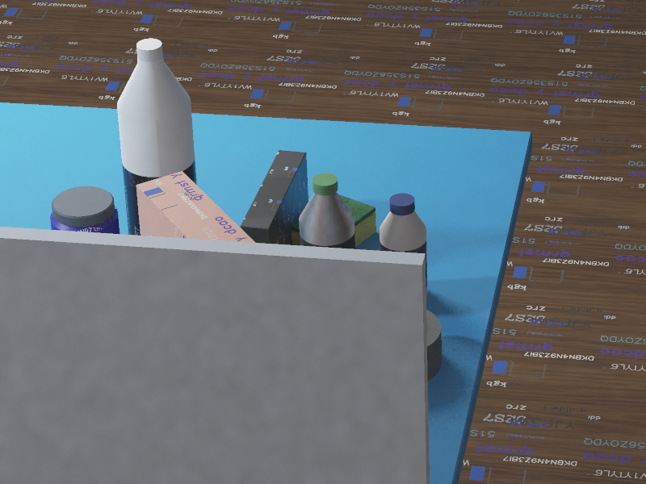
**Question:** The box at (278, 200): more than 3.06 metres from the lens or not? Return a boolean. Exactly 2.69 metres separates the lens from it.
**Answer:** False

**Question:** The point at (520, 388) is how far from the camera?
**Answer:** 3.48 metres

